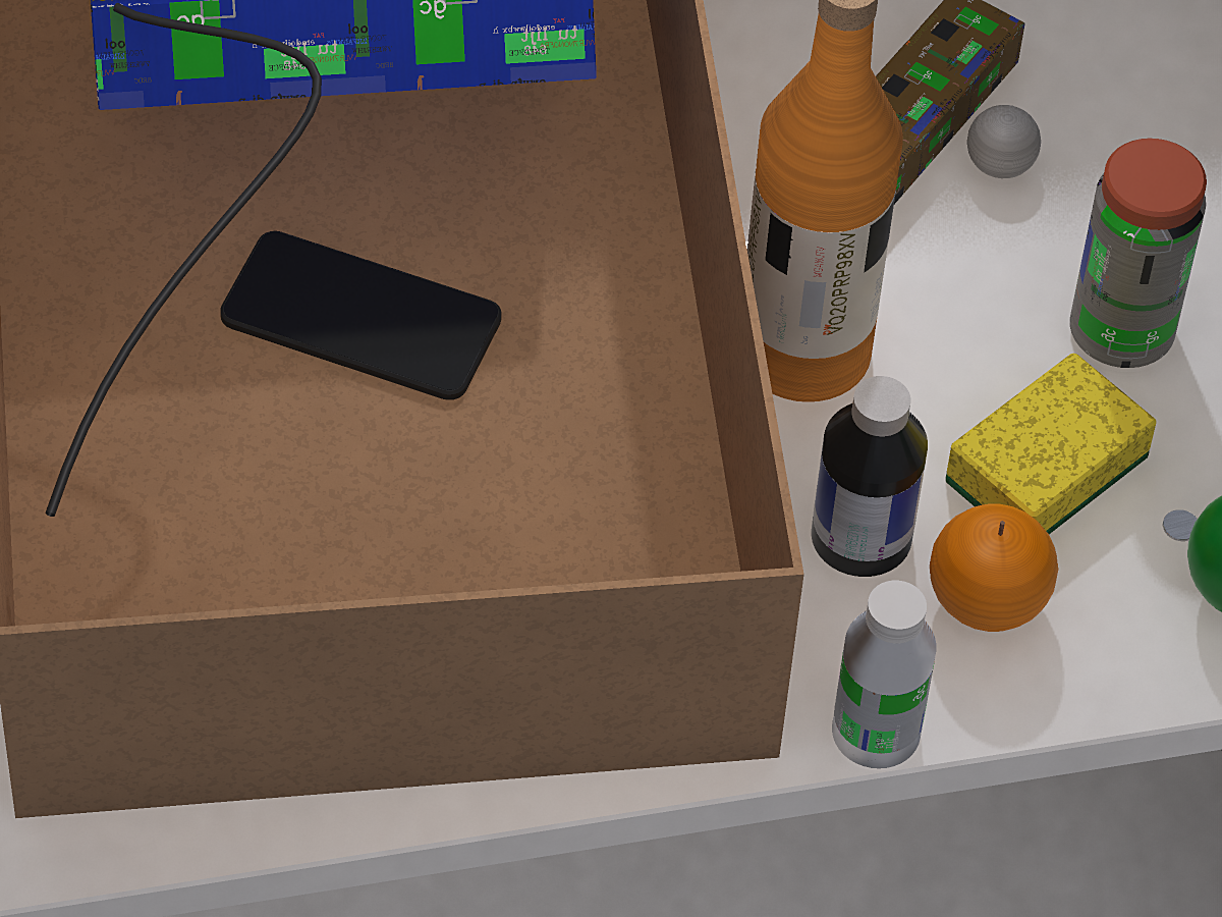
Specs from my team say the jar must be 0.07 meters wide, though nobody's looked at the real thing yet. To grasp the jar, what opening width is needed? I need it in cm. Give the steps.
Distance from the camera ≈ 238.6 cm
Edge pixels: (1086, 242), (1191, 264)
Size in pixels = sqrt((1191 - 1086)^2 + (264 - 242)^2) = 107 px
Focal length ≈ 4350 px
True size = distance from the camera * size in pixels / focal length = 238.6 * 107 / 4350 = 5.9 cm
